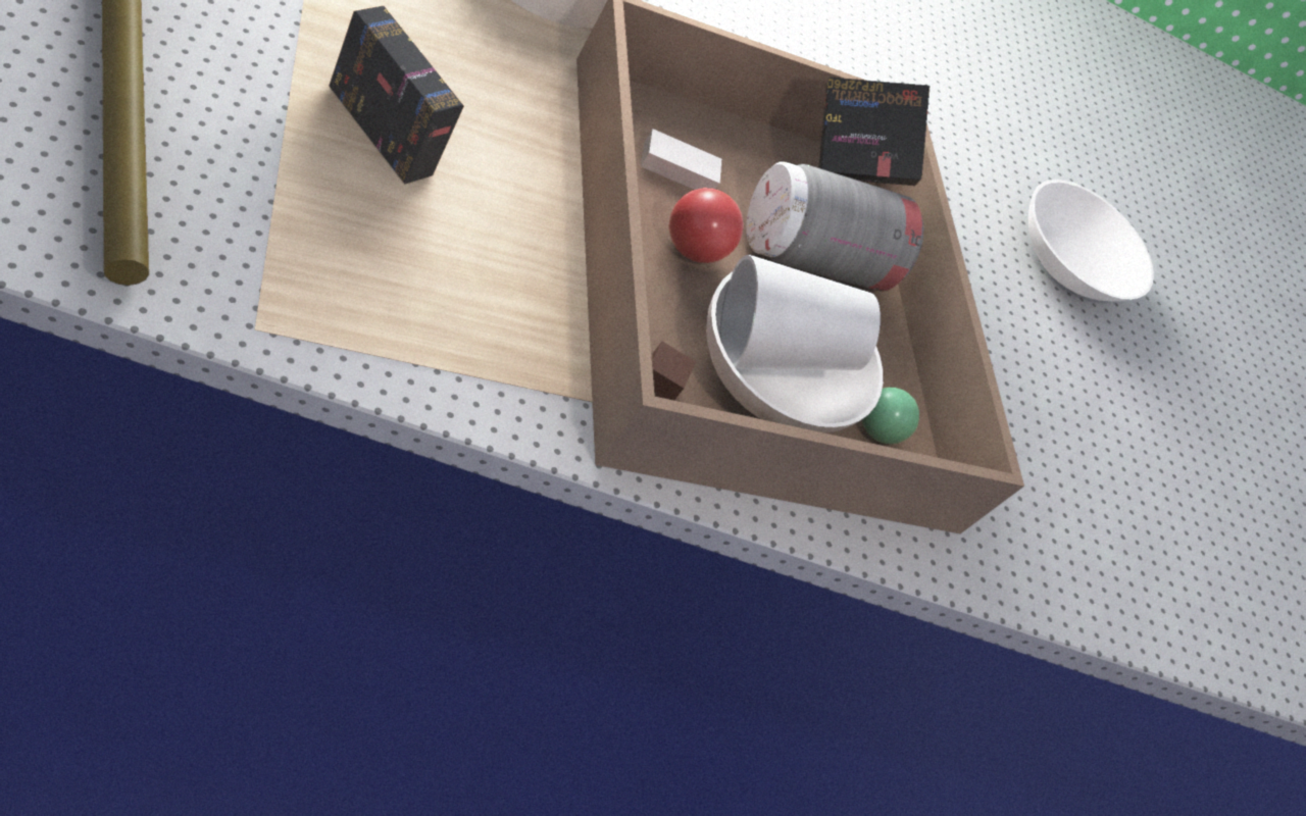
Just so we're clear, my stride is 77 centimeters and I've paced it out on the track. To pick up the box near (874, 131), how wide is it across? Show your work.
Depth ≈ 99.8 cm
Edge pixels: (822, 126), (925, 136)
Apparent span = sqrt((925 - 822)^2 + (136 - 126)^2) = 103 px
Focal length ≈ 1250 px
Physical span = depth * apparent span / focal length = 99.8 * 103 / 1250 = 8.2 cm
